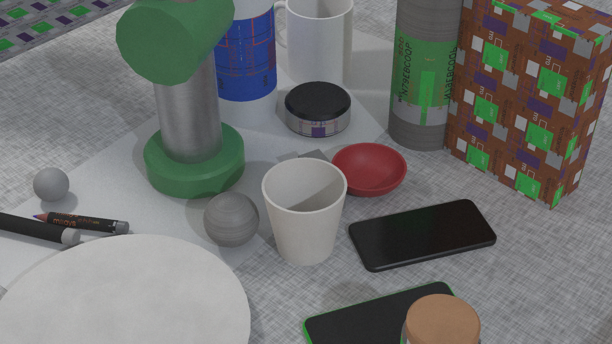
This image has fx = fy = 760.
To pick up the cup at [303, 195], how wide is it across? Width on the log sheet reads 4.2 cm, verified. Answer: 4.2 cm
